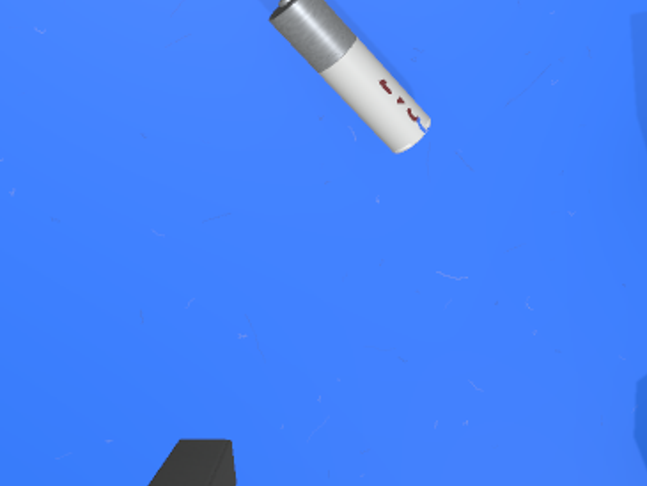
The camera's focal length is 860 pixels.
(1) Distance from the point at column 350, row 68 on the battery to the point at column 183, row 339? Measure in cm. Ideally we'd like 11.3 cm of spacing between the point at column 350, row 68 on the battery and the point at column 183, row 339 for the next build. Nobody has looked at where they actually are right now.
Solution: 9.3 cm
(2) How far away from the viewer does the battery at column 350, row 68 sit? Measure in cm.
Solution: 22.7 cm
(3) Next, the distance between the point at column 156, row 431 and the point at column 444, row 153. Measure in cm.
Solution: 11.7 cm
